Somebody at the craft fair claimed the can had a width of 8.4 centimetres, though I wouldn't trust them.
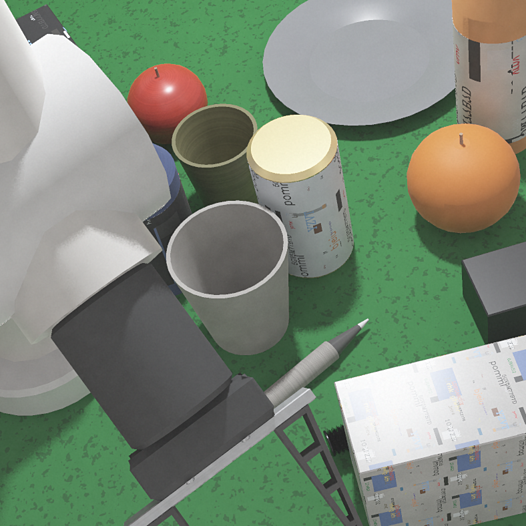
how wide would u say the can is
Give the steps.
Distance from the camera ≈ 79.9 cm
Edge pixels: (259, 203), (344, 189)
Apparent size = sqrt((344 - 259)^2 + (203 - 189)^2) = 86 px
Focal length ≈ 1090 px
Real size = distance from the camera * apparent size / focal length = 79.9 * 86 / 1090 = 6.3 cm
